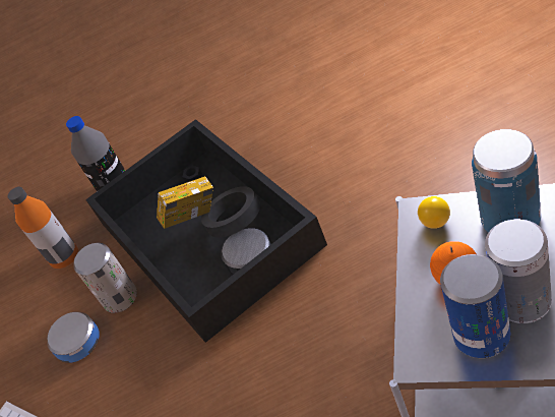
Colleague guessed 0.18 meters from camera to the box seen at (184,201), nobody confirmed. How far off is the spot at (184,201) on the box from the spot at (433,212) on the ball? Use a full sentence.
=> As the crow flies, the spot at (433,212) on the ball to the spot at (184,201) on the box is 0.471 meters.
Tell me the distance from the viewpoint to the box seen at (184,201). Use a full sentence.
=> The distance from the camera to the box seen at (184,201) is 1.384 meters.
